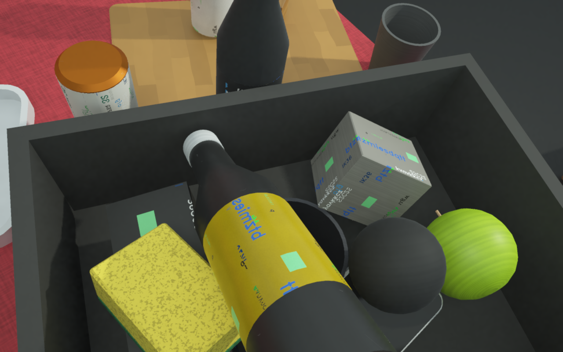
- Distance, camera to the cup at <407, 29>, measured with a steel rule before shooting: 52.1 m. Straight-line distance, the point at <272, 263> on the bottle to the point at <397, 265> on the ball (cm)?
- approx. 10.2 cm
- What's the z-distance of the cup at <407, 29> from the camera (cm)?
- About 52.1 cm, going by the photo. Is 52.1 m a typo?
